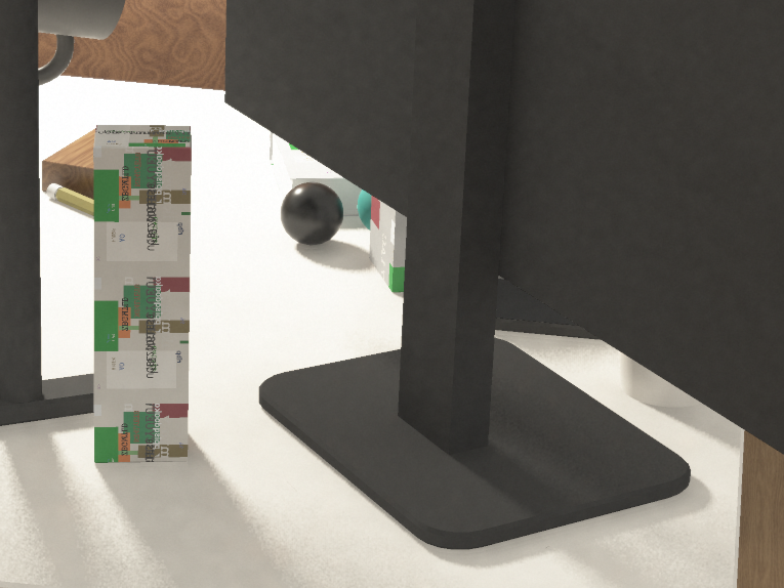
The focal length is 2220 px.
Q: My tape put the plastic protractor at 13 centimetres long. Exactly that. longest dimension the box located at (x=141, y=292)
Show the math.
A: Distance ≈ 116.8 cm
Edge pixels: (142, 125), (142, 461)
Size in the image = 461 - 125 = 336 px
Actual size = distance * size in the image / focal length = 116.8 * 336 / 2220 = 17.7 cm
